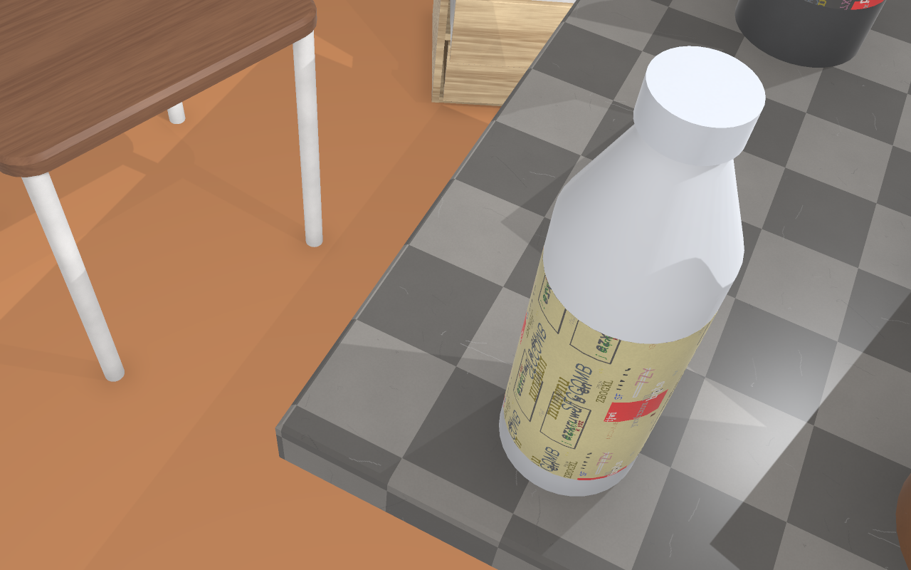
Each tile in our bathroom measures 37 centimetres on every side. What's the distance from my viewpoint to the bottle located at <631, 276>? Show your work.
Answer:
True size ≈ 5.5 cm
Edge pixels: (549, 225), (715, 314)
Size in the image = √((715 − 549)² + (314 − 225)²) = 188 px
Focal length ≈ 920 px
Distance from the camera = focal length × true size / size in the image = 920 × 5.5 / 188 = 26.9 cm
